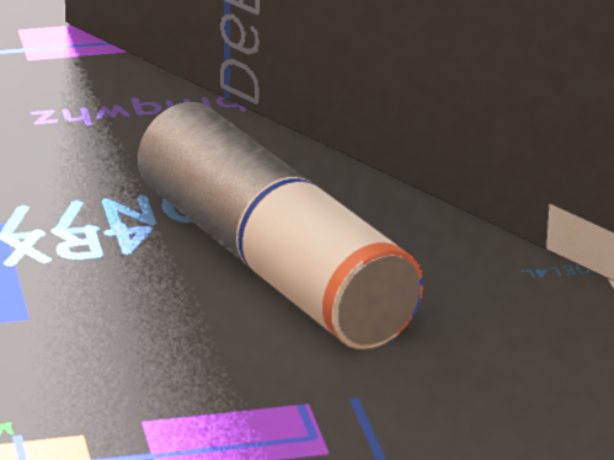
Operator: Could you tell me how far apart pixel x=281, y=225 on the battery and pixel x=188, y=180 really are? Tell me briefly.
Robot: Just about 2.7 centimetres.
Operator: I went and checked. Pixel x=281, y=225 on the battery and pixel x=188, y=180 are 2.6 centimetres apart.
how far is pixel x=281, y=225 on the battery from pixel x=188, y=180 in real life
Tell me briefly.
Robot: 2.6 centimetres
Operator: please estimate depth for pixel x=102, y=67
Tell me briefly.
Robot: The depth is 52.4 centimetres.
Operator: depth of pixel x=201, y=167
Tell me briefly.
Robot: Depth: 45.7 centimetres.
